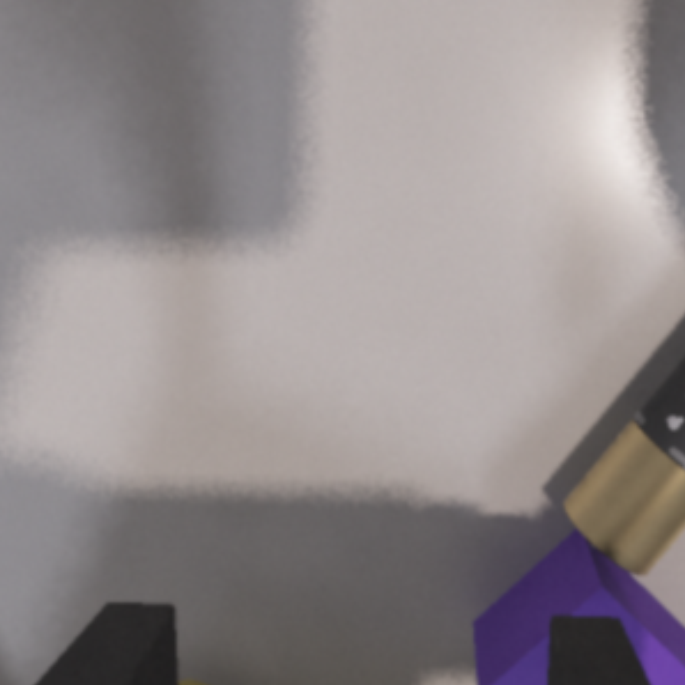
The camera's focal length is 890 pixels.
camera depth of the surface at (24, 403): 131 millimeters.
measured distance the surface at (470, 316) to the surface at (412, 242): 13 millimeters.
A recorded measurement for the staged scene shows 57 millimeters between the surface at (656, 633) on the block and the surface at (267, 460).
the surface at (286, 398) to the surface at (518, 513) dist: 37 millimeters.
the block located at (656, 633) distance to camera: 114 millimeters.
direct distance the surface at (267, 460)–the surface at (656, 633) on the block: 57 millimeters.
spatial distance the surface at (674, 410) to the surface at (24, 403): 88 millimeters.
